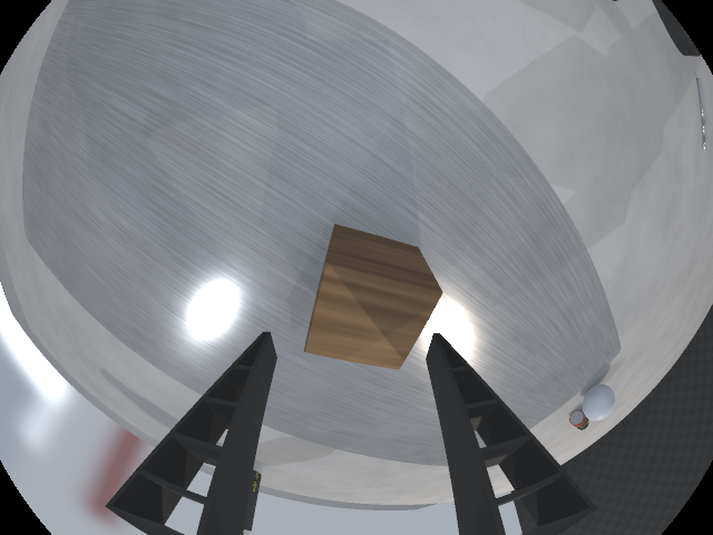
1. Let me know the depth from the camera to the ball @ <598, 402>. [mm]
around 148 millimetres
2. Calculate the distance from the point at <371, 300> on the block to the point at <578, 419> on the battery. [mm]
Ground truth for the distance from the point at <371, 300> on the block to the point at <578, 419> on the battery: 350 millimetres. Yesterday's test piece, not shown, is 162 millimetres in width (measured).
350 millimetres
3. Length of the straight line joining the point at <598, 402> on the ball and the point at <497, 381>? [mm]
around 169 millimetres
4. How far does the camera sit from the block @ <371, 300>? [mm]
around 69 millimetres
